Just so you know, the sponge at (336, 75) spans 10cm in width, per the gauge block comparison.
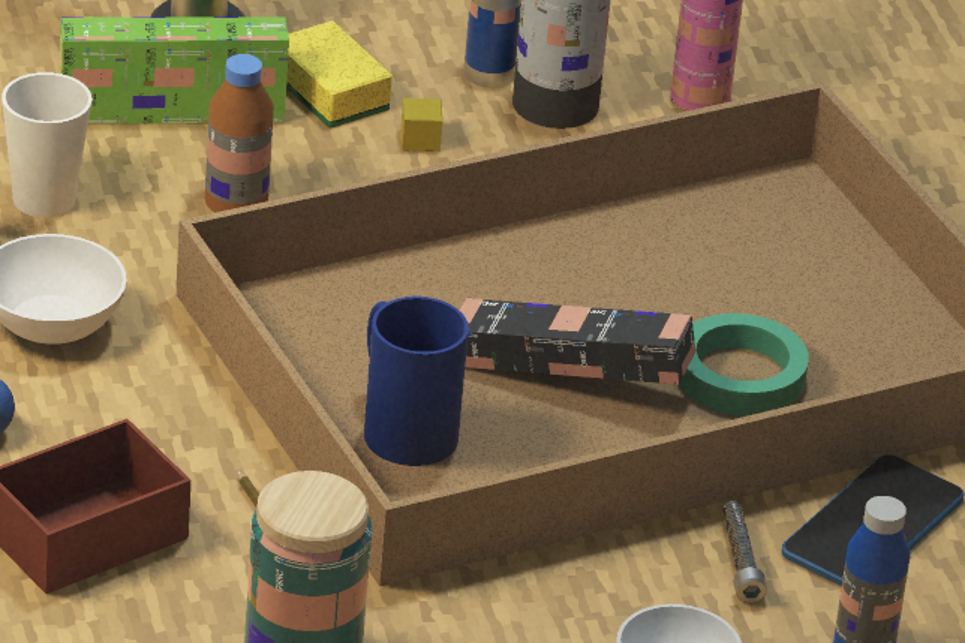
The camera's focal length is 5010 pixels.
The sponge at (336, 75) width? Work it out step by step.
Physical size ≈ 10.0 cm, as given
No estimate is needed, so the answer is 10.0 cm.
